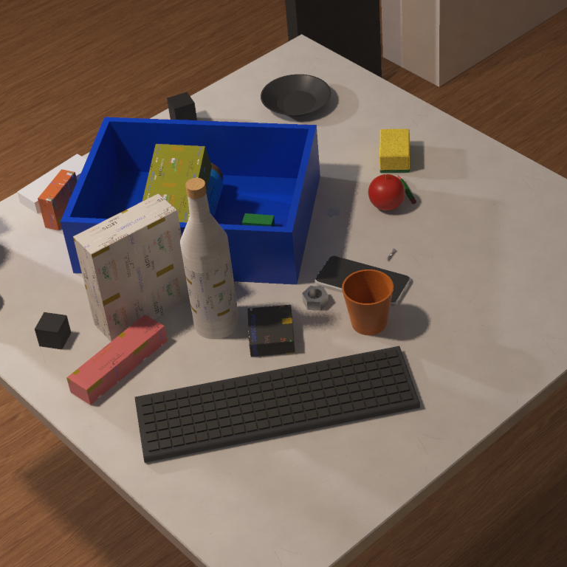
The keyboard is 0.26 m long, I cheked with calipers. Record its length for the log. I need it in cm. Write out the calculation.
Actual size = 26.0 cm (given)
So the length is 26.0 cm.
